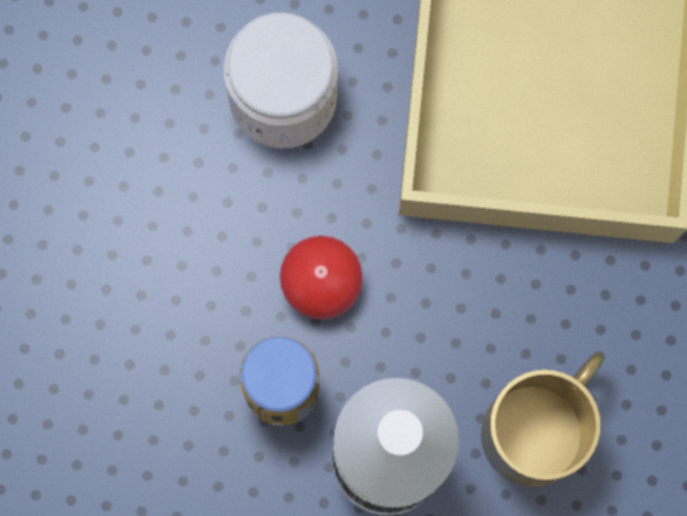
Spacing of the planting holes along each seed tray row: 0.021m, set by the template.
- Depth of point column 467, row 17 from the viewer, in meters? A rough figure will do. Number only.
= 1.9
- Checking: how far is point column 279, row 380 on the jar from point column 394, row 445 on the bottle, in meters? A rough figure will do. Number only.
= 0.2
